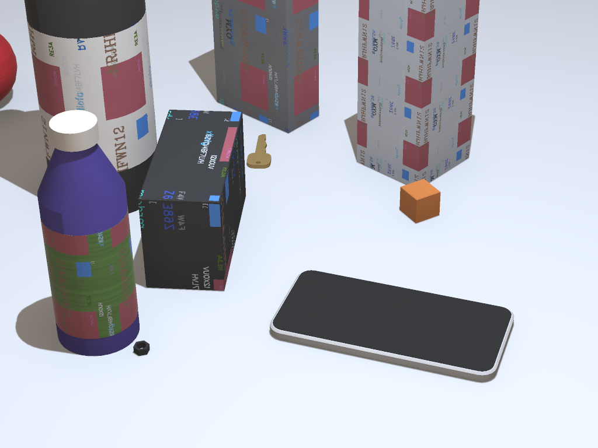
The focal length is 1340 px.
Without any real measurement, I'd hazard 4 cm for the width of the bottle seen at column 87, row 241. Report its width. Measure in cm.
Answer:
~5.6 centimetres.
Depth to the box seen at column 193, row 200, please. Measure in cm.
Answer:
~92.5 centimetres.
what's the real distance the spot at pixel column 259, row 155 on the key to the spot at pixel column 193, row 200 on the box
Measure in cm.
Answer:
~20 centimetres.
